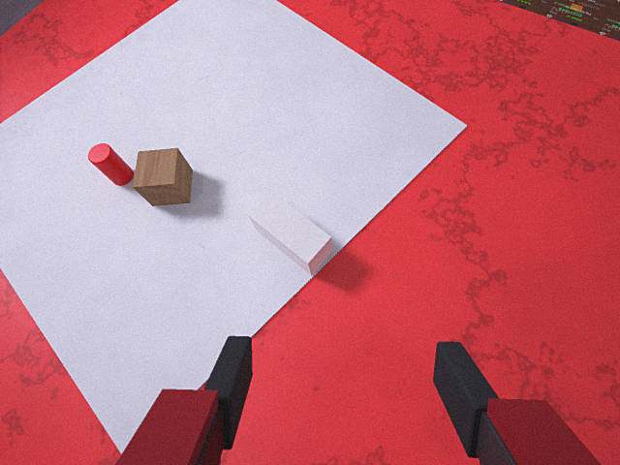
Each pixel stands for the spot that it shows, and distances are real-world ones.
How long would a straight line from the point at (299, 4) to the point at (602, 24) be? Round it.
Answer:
It comes to 130 centimetres.
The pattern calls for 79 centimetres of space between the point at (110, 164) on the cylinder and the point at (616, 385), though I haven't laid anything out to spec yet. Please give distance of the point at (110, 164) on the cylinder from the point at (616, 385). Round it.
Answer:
About 40 centimetres.
